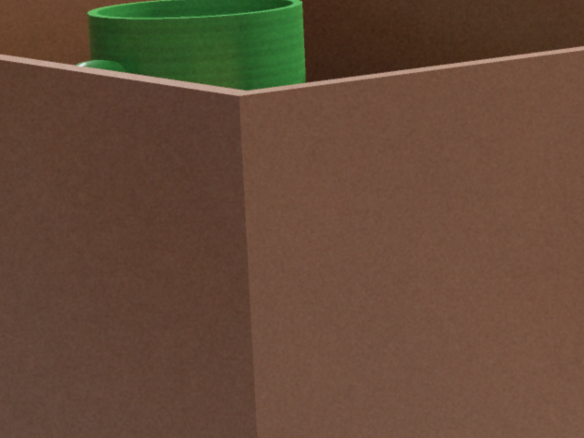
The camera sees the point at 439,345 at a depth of 46.8 cm.
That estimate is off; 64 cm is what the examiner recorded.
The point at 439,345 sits 64 cm from the camera.
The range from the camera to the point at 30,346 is 71.5 cm.
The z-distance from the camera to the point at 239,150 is 59.5 cm.
